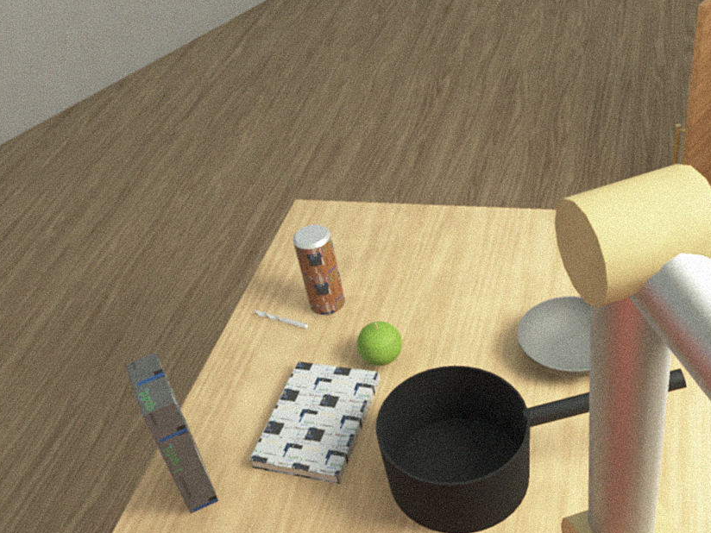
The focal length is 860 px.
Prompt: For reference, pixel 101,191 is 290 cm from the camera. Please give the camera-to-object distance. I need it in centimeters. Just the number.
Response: 290

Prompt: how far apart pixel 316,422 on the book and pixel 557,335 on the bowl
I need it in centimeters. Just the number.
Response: 34

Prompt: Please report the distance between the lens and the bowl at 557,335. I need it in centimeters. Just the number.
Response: 114

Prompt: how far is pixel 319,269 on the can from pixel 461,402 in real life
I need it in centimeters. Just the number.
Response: 28.2

